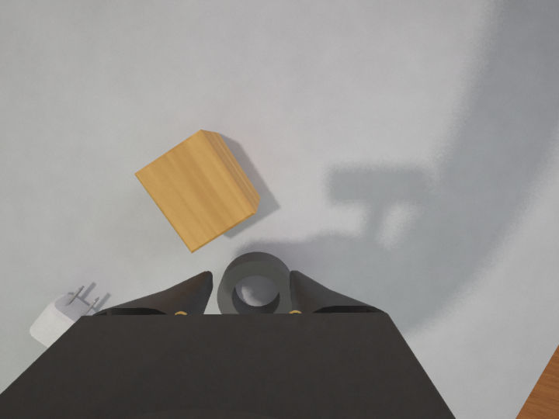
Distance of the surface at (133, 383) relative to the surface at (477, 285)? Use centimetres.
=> 24.5 cm.
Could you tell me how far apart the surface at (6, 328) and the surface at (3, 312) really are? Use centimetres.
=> 1.3 cm.
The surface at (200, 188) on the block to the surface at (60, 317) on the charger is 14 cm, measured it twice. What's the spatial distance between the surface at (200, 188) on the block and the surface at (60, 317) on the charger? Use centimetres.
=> 14 cm.
